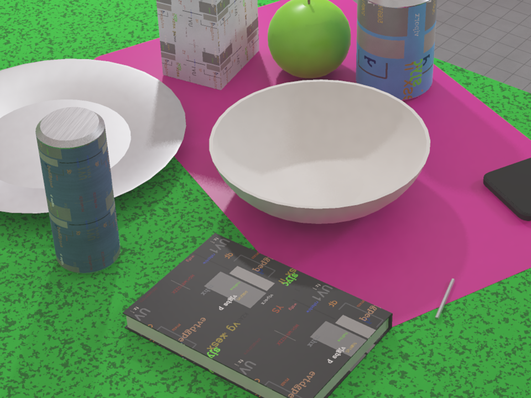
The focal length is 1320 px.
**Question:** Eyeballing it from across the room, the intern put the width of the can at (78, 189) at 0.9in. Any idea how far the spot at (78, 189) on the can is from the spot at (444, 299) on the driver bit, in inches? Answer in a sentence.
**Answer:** I get 11.7in.

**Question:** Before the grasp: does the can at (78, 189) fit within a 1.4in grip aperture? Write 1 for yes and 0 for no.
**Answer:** 0

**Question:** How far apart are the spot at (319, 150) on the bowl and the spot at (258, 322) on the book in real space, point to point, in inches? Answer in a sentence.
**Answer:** That's roughly 9.5in.

